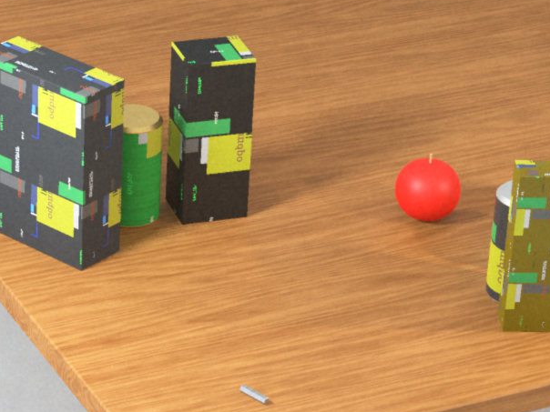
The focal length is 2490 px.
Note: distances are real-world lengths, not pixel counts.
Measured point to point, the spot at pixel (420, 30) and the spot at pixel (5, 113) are 2.6 feet apart.
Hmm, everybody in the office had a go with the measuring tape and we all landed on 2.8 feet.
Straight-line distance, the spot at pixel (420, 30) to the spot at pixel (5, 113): 2.8 feet.
